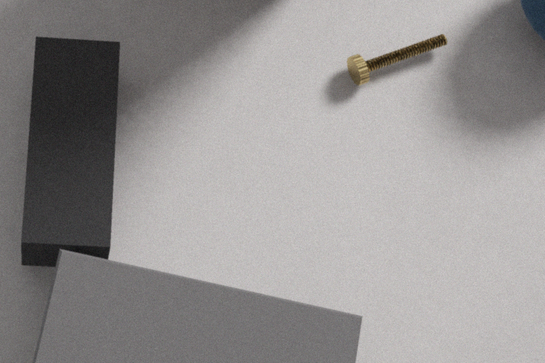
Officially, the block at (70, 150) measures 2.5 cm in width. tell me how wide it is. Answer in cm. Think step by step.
Real size ≈ 2.5 cm (your figure)
Answer: 2.5 cm
